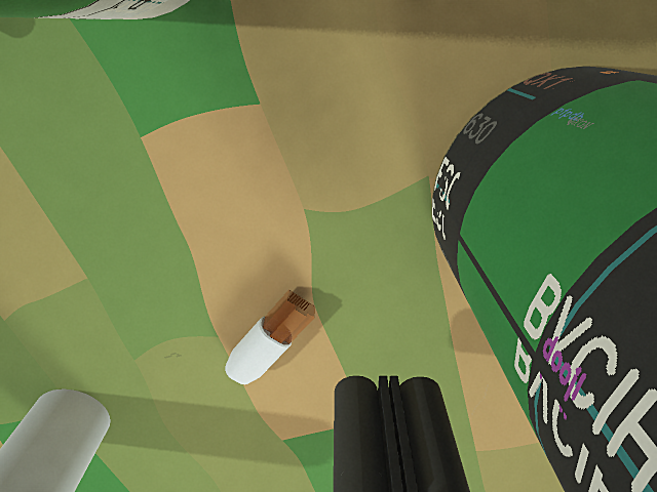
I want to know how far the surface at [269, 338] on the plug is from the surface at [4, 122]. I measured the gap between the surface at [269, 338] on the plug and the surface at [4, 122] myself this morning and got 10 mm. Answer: That 10 mm doesn't fit this picture. I'd estimate 10.3 centimetres.
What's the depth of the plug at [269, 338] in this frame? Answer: 14.8 centimetres
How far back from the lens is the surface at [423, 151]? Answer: 13 centimetres
